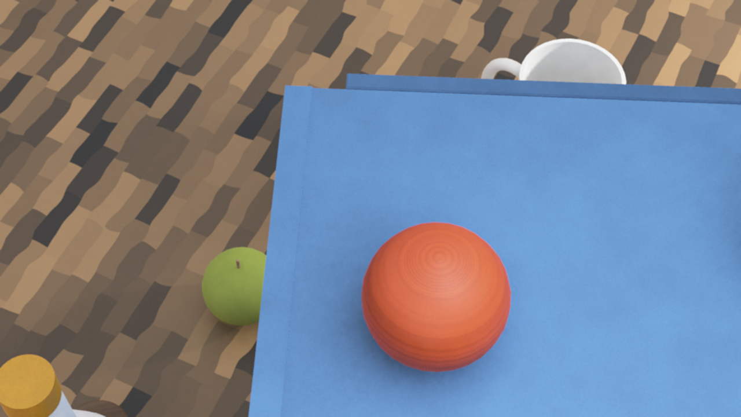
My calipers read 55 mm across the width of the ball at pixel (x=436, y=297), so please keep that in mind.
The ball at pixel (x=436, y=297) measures 55 mm across.
